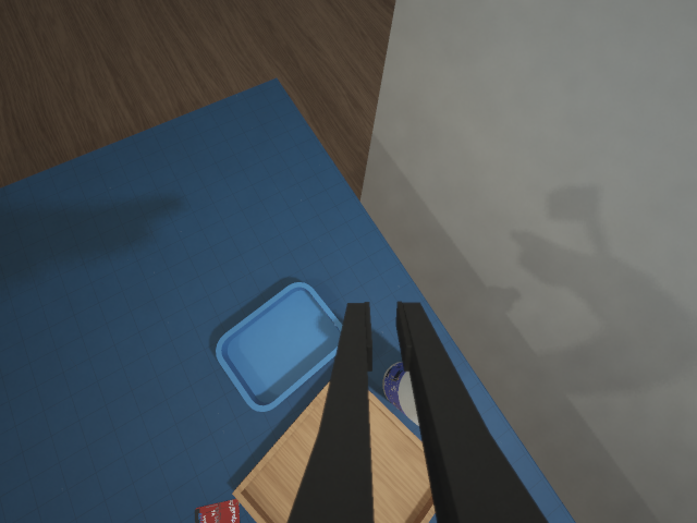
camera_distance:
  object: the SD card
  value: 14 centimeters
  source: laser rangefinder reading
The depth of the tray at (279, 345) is 43 centimeters.
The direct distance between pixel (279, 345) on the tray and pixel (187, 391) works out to 14 centimeters.
